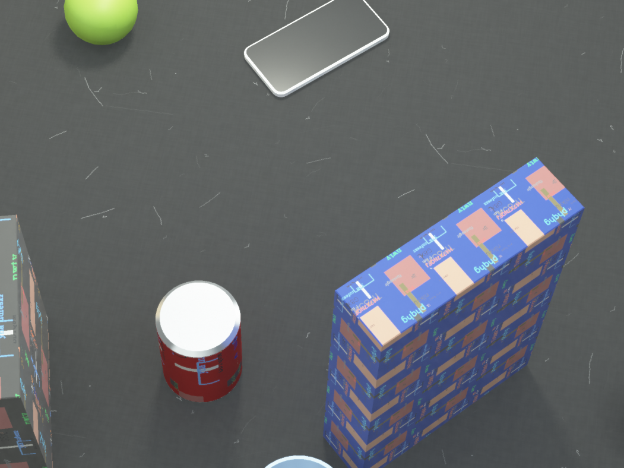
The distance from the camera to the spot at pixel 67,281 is 145 cm.
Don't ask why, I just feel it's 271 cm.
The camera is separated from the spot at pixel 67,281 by 145 cm.
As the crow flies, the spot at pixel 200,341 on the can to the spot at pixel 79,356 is 17 cm.
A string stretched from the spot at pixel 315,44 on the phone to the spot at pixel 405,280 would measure 52 cm.
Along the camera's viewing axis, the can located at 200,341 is 130 cm out.
